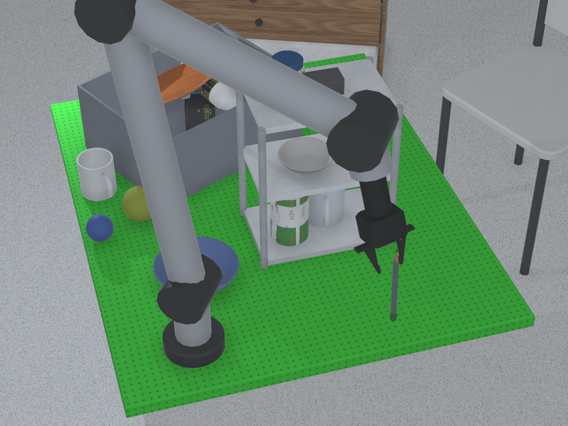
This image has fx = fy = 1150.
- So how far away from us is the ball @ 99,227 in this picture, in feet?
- Its depth is about 7.7 ft.
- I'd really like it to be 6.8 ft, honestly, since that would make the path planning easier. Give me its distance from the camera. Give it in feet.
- Approximately 7.7 ft.
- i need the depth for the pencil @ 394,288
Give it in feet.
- Roughly 6.2 ft from the viewpoint.
